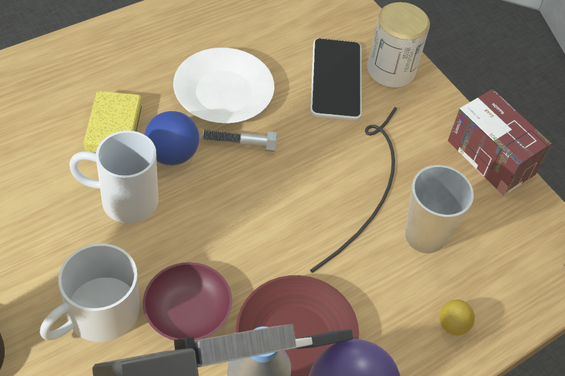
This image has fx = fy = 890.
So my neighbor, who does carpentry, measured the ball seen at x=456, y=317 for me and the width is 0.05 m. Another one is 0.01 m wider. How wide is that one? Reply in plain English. Going by the figure you gave, it's 0.06 m.
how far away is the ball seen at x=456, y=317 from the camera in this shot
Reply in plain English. 1.27 m.
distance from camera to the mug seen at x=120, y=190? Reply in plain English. Depth: 1.28 m.
